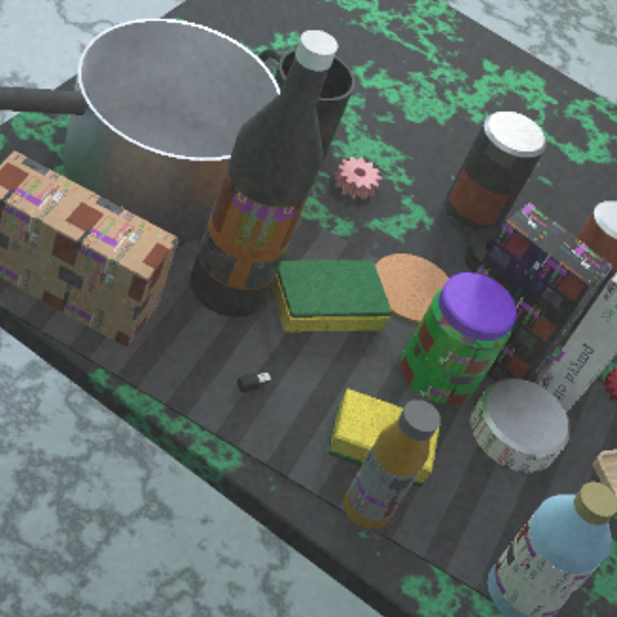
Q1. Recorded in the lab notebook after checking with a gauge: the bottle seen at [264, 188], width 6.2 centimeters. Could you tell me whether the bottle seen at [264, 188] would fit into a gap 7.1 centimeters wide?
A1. Yes

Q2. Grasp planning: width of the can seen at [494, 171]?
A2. The width of the can seen at [494, 171] is 5.2 centimeters.

